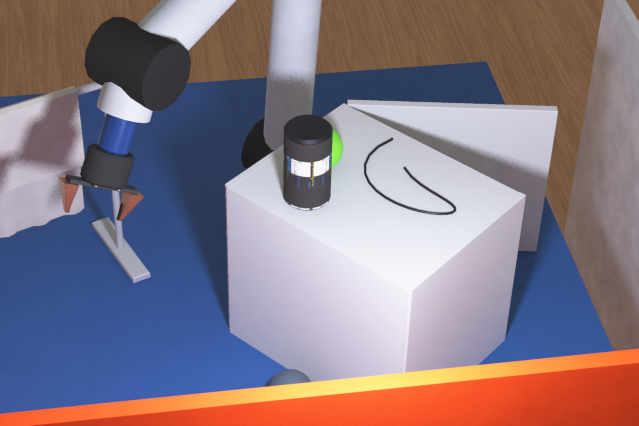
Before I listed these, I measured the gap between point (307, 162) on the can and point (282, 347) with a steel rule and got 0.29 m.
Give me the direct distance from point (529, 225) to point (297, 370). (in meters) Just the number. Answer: 0.43
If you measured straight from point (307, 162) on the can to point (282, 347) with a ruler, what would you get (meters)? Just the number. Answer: 0.29
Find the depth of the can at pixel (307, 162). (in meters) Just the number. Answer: 1.67
